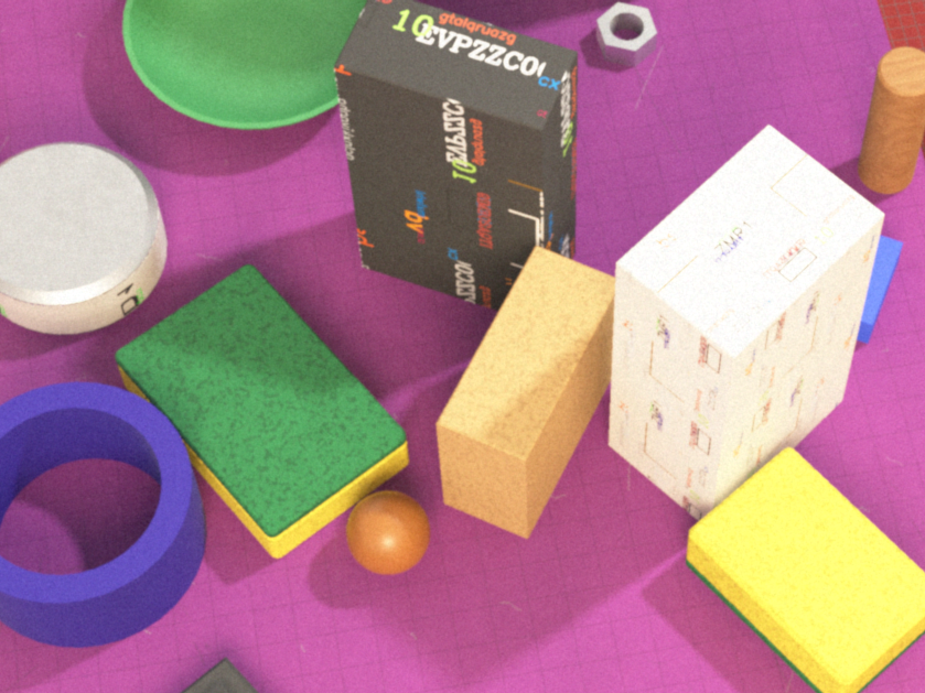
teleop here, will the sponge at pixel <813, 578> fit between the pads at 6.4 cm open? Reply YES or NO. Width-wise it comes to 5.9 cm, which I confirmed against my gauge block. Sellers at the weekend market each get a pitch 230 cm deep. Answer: YES
